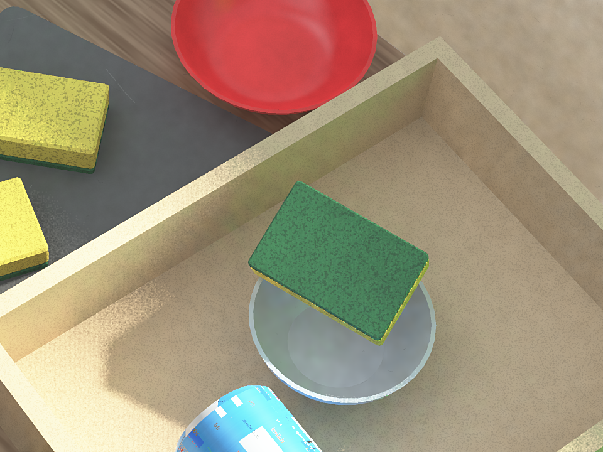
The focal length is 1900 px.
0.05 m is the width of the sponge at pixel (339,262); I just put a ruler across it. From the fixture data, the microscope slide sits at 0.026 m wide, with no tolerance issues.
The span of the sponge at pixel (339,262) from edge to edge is 0.05 m.
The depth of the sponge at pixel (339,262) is 0.92 m.
